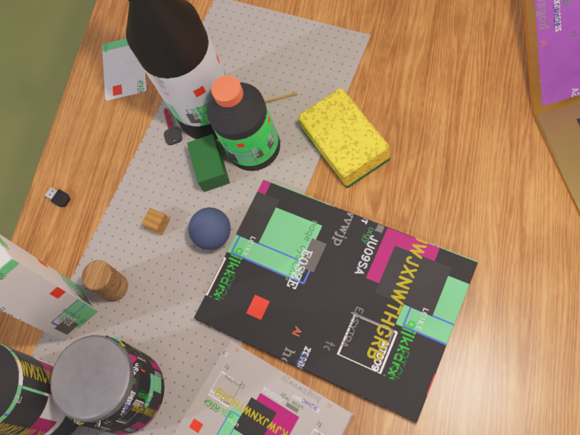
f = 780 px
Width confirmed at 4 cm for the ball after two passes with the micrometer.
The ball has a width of 4 cm.
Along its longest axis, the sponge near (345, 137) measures 9 cm.
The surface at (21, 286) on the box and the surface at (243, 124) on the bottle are 24 cm apart.
